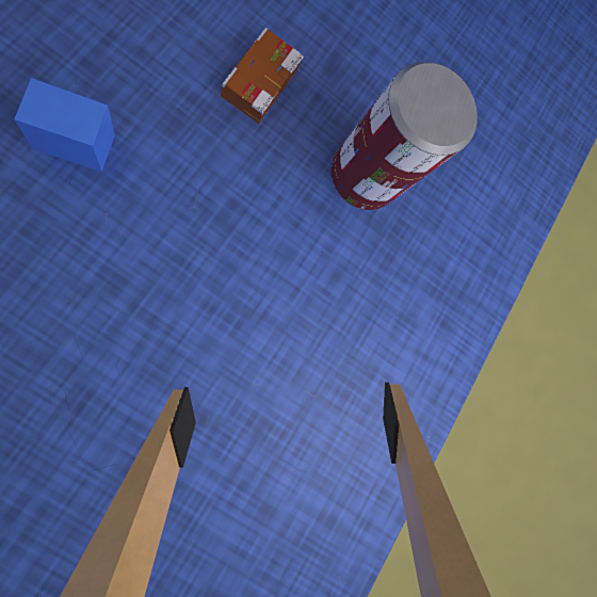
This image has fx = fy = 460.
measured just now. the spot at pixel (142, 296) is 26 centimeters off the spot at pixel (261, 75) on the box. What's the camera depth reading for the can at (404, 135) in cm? 37.4 cm
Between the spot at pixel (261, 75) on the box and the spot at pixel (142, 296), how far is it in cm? 26 cm
